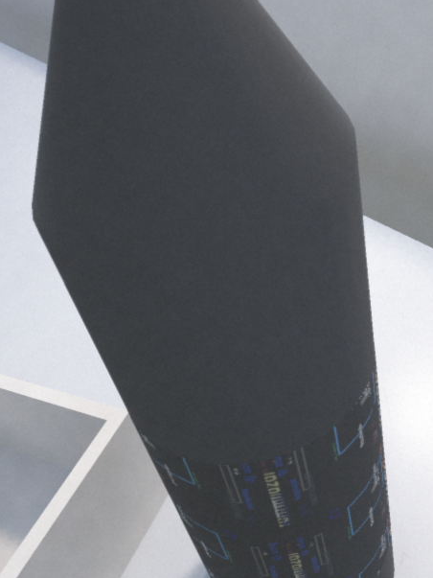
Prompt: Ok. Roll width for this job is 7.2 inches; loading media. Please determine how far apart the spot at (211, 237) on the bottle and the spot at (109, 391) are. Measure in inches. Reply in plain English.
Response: roughly 12.6 inches

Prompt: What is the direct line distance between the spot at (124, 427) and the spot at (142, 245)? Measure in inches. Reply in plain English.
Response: Straight line: 7.8 inches.

